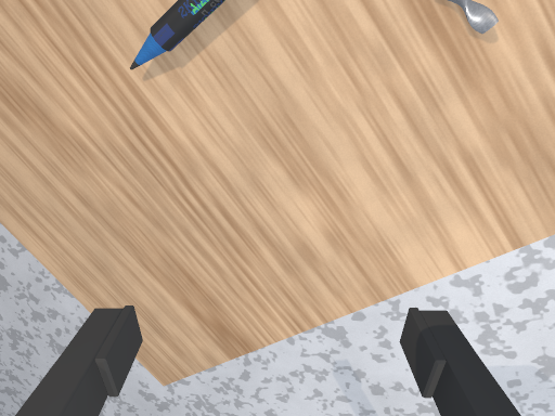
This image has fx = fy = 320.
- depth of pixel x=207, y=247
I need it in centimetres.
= 22.8
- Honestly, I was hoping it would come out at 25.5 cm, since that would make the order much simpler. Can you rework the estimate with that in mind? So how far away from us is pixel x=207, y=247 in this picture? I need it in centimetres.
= 22.8
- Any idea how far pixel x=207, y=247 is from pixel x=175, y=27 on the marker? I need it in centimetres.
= 13.7
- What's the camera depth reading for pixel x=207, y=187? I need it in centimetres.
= 20.8
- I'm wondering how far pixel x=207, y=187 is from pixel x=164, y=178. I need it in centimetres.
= 3.1
